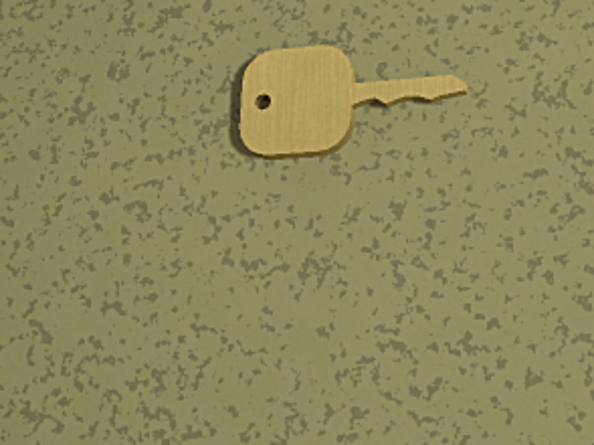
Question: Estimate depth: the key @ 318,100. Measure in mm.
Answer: 251

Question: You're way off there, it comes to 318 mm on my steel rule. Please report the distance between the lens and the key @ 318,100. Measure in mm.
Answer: 318

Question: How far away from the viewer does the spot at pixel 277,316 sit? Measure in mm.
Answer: 307

